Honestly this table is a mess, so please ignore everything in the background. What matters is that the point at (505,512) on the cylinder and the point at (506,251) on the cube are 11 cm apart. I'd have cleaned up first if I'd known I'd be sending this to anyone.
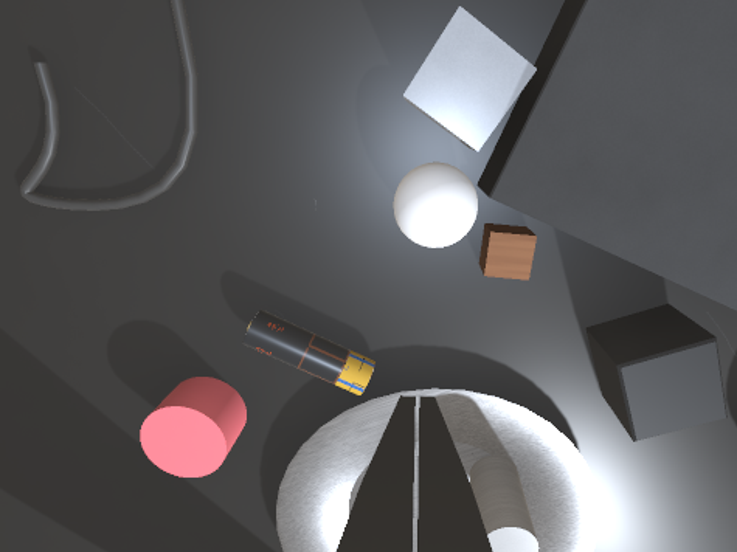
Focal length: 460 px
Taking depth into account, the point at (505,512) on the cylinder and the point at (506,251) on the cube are 11 cm apart.
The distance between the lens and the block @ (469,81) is 14.7 cm.
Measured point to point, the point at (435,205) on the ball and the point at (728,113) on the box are 9.6 cm apart.
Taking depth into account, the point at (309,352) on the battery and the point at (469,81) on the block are 12.4 cm apart.
